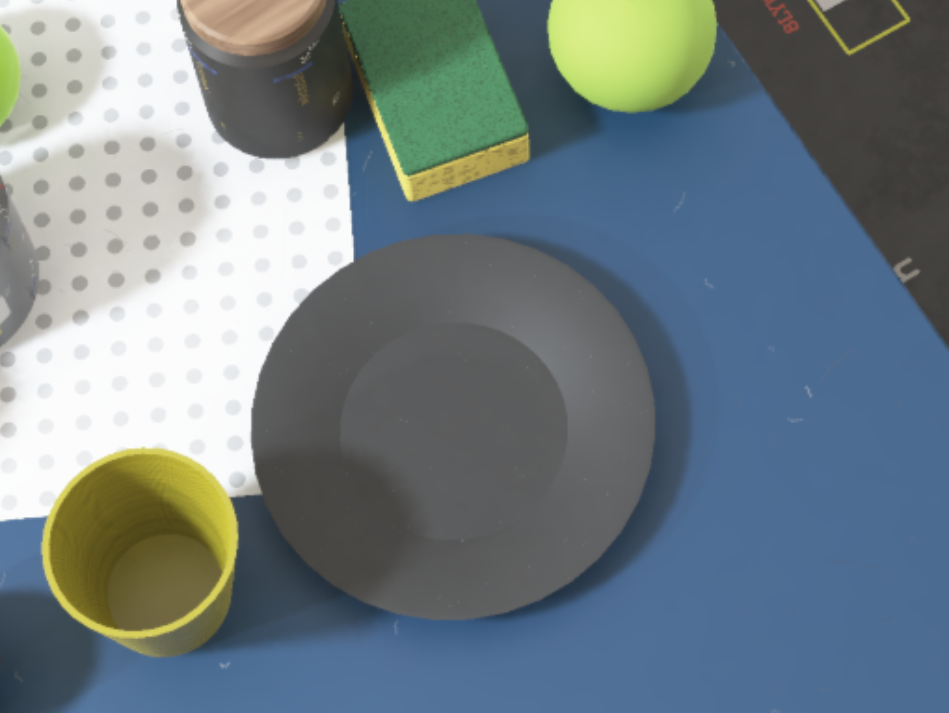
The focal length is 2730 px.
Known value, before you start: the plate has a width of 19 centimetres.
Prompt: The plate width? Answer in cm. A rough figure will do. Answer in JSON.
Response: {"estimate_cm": 19}

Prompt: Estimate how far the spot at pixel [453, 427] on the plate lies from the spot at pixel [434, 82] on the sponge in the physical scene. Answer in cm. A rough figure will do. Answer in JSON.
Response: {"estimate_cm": 17}

